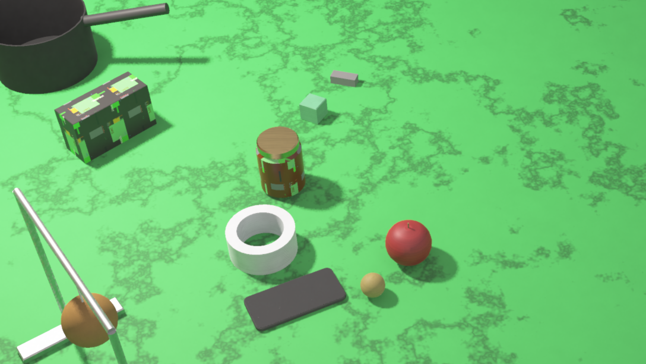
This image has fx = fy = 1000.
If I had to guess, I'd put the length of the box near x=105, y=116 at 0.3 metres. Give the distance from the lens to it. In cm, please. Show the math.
Real span ≈ 16.7 cm
Edge pixels: (64, 139), (149, 95)
Span in the image = √((149 − 64)² + (139 − 95)²) = 96 px
Distance = focal length × real span / span in the image = 1000 × 16.7 / 96 = 174.0 cm
